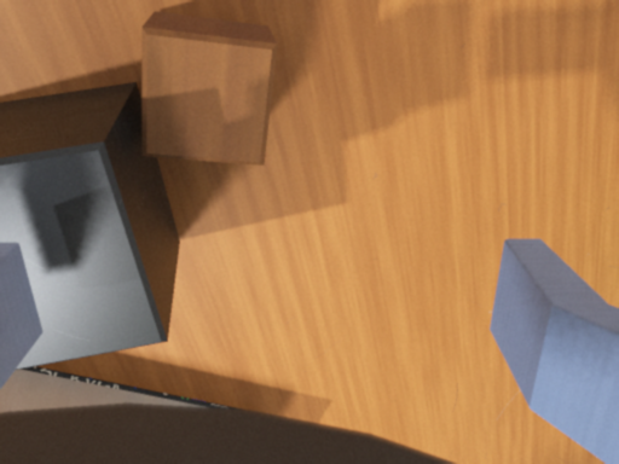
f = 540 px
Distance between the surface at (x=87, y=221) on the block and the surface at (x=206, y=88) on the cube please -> The segment joining the surface at (x=87, y=221) on the block and the surface at (x=206, y=88) on the cube has a length of 4.3 cm.
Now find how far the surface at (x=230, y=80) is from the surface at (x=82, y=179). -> The 3D distance between the surface at (x=82, y=179) and the surface at (x=230, y=80) comes to 4.3 cm.
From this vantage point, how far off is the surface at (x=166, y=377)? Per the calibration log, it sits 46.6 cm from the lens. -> The camera is separated from the surface at (x=166, y=377) by 46.6 cm.
